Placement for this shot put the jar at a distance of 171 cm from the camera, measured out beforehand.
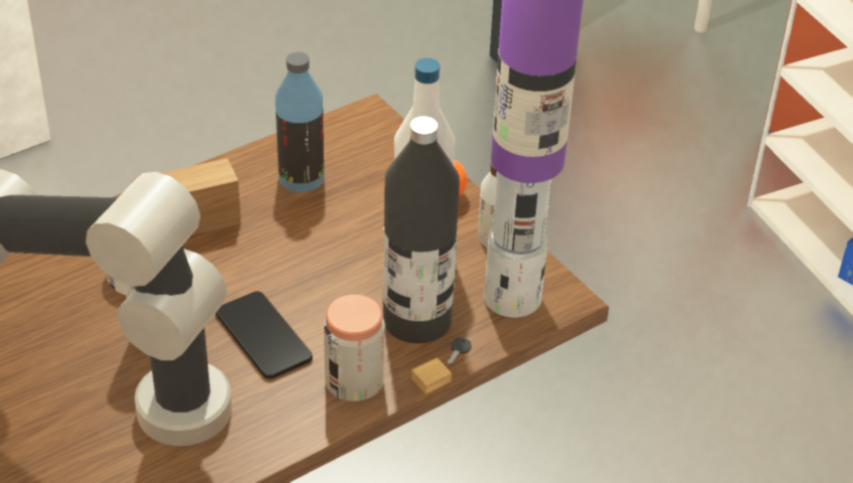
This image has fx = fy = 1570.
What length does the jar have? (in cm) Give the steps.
Distance from the camera ≈ 171.0 cm (your figure)
Edges: (354, 295), (354, 400)
Size in pixels = 400 - 295 = 105 px
Real size = distance from the camera * size in pixels / focal length = 171.0 * 105 / 1570 = 11.4 cm
